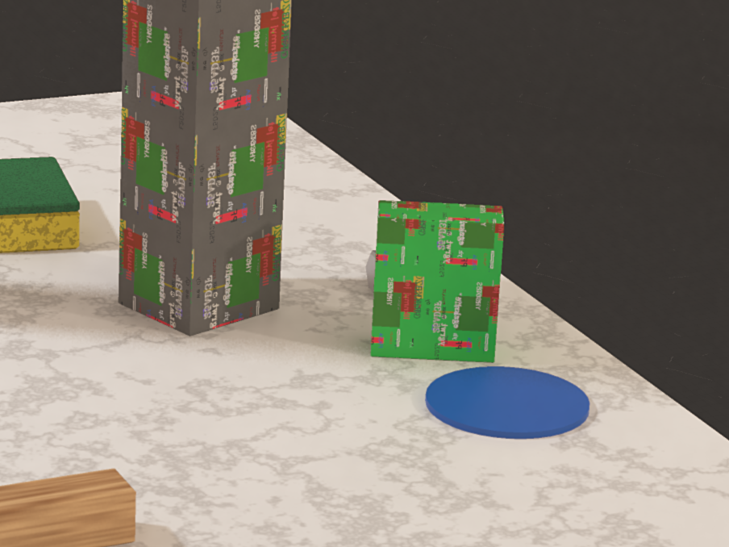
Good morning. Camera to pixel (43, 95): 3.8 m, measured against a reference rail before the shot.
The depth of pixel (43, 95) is 3.8 m.
